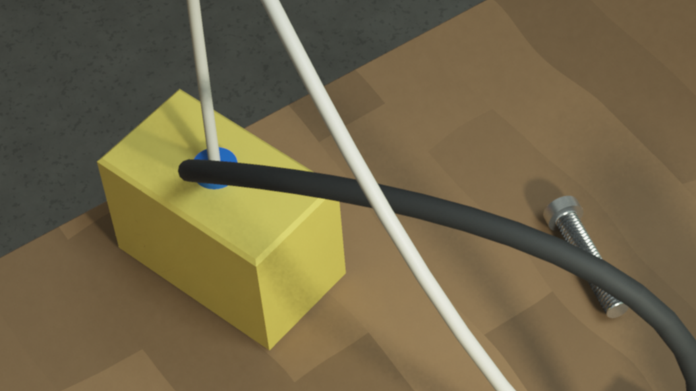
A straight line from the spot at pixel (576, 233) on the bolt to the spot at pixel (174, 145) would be 199 mm long.
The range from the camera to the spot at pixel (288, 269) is 821 mm.
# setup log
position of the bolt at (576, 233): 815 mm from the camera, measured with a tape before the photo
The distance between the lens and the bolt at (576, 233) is 815 mm.
